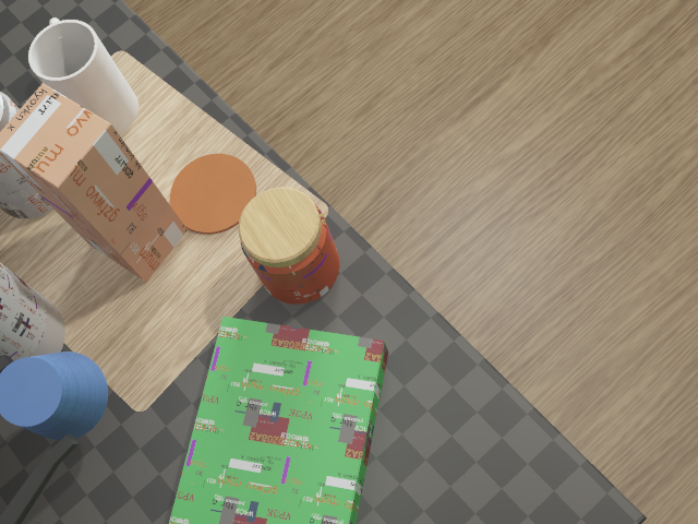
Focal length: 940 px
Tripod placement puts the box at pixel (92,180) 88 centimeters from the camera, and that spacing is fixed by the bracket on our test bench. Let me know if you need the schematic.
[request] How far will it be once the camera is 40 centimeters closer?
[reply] 48 centimeters
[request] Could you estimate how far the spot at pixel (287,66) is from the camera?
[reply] 249.8 centimeters
